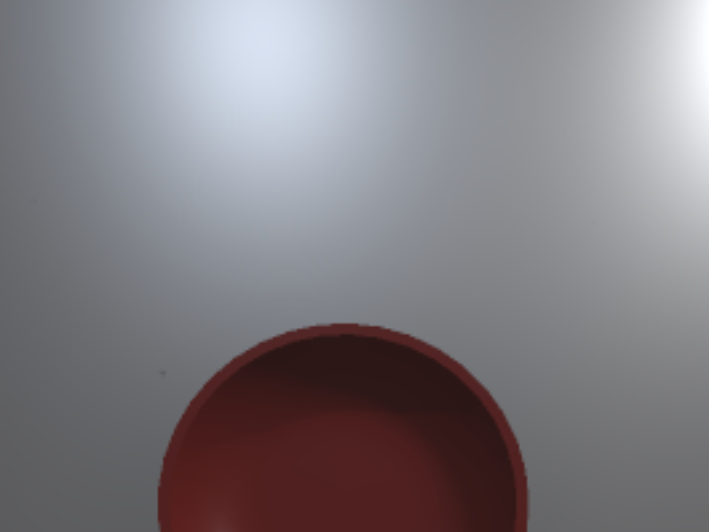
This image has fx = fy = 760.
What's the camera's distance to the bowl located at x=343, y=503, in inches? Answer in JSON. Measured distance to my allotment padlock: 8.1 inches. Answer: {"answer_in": 7.4}
